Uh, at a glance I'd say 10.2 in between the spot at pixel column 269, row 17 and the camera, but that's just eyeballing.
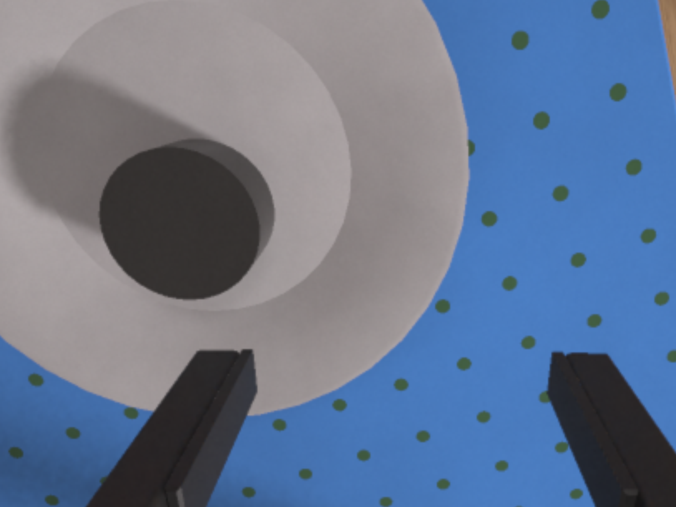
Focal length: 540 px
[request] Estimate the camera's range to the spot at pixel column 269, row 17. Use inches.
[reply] Measured from the camera, the spot at pixel column 269, row 17 is 8.4 in away.
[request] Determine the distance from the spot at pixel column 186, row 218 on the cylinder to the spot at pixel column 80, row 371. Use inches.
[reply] Taking depth into account, the spot at pixel column 186, row 218 on the cylinder and the spot at pixel column 80, row 371 are 3.8 in apart.
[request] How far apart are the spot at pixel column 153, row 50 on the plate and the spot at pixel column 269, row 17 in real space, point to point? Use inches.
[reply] The segment joining the spot at pixel column 153, row 50 on the plate and the spot at pixel column 269, row 17 has a length of 1.9 in.
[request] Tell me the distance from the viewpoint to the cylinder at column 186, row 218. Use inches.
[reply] The camera depth at the cylinder at column 186, row 218 is 8.3 in.
